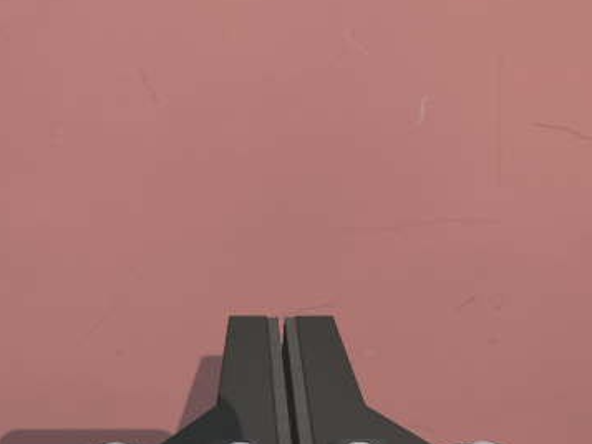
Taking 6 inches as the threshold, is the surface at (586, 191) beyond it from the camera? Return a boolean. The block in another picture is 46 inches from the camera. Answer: False
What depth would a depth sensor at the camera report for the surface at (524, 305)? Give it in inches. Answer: About 5.2 inches.
